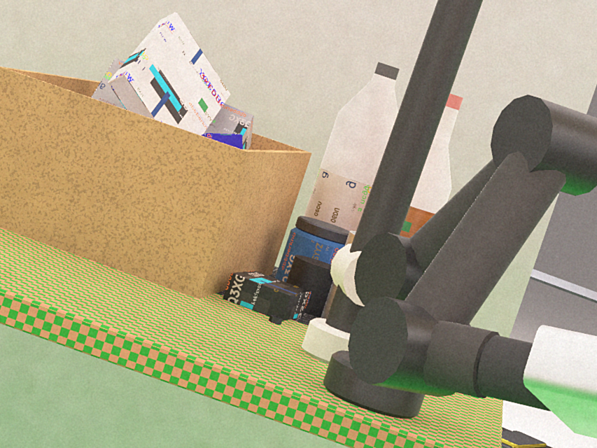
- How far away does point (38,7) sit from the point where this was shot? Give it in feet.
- Approx. 8.6 feet
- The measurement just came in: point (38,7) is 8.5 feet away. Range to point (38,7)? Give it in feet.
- 8.5 feet
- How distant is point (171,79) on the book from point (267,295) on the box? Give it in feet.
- Approx. 1 foot
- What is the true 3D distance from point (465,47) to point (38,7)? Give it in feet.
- Approx. 3.5 feet
